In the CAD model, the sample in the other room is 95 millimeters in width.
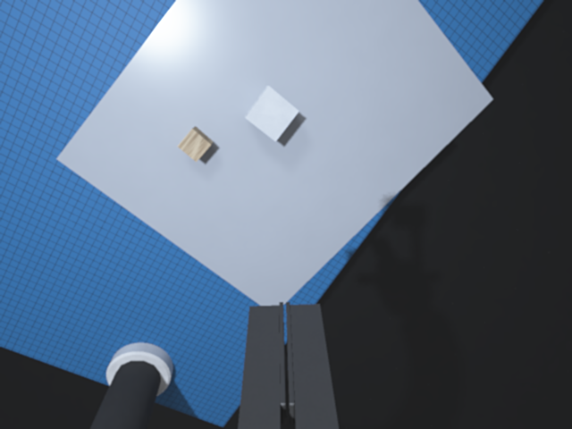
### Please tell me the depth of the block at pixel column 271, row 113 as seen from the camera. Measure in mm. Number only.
384

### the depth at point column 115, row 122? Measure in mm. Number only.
409

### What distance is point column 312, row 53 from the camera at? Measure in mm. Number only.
406

